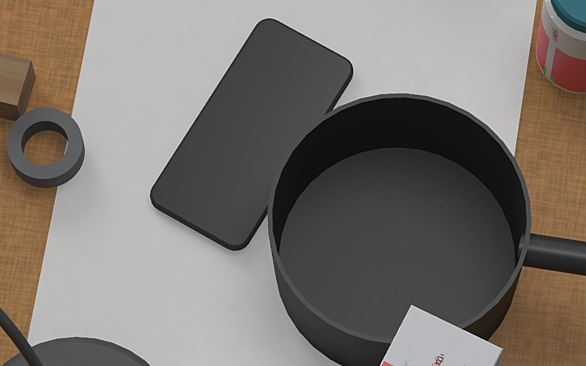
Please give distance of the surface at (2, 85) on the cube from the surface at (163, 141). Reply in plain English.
Straight-line distance, the surface at (2, 85) on the cube to the surface at (163, 141): 0.4 ft.
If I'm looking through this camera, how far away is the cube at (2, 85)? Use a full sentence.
The distance from the camera to the cube at (2, 85) is 6.6 ft.
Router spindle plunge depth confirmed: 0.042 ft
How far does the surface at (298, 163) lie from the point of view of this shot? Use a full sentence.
The z-distance from the camera to the surface at (298, 163) is 6.4 ft.
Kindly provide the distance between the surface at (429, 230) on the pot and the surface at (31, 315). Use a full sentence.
The segment joining the surface at (429, 230) on the pot and the surface at (31, 315) has a length of 0.9 ft.
